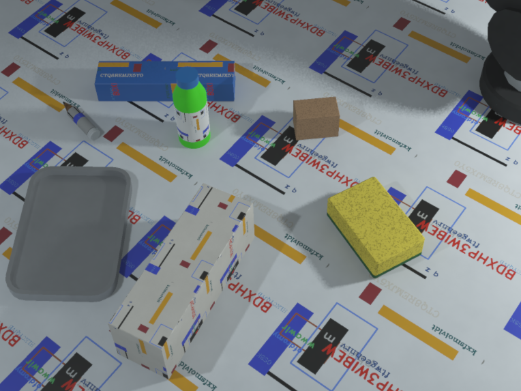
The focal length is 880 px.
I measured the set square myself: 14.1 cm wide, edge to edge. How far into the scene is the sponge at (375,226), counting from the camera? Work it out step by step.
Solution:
True span: about 8.1 cm
Edge pixels: (349, 244), (400, 207)
Span in the image = sqrt((400 - 349)^2 + (244 - 207)^2) = 63 px
Depth = focal length * true span / span in the image = 880 * 8.1 / 63 = 113.1 cm
